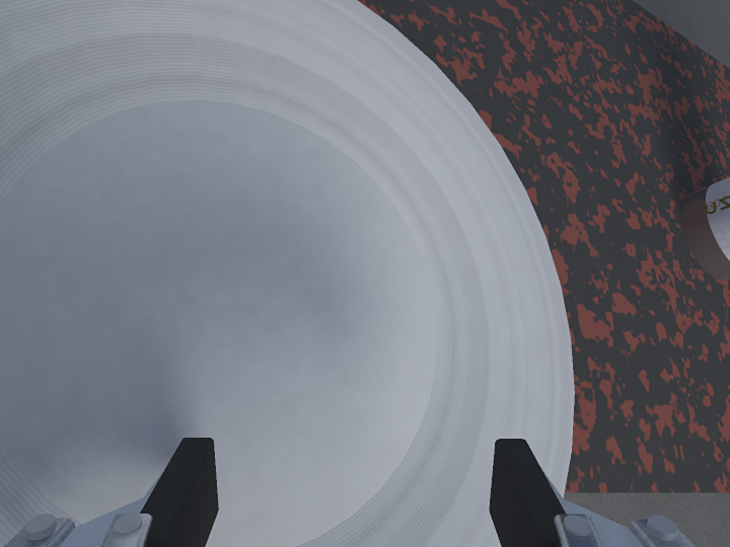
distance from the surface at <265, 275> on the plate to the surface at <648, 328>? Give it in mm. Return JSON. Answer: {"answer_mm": 205}
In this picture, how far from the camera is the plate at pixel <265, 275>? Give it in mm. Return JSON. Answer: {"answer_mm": 160}
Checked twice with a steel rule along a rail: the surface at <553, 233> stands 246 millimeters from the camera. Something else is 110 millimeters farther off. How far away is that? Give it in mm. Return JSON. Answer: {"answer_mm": 356}
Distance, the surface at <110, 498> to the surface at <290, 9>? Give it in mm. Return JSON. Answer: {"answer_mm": 161}
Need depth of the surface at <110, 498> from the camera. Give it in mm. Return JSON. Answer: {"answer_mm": 123}
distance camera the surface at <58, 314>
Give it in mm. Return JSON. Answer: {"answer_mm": 129}
